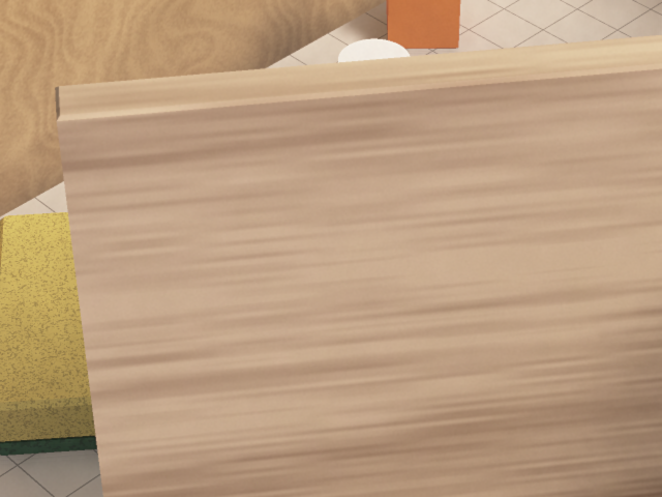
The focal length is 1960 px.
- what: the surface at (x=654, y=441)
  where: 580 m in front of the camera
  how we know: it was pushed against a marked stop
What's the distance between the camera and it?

About 581 mm, going by the photo. Is 580 m a typo?

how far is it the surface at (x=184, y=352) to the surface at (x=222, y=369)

13 mm

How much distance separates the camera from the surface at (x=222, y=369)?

537 mm

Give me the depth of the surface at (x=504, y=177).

506 mm

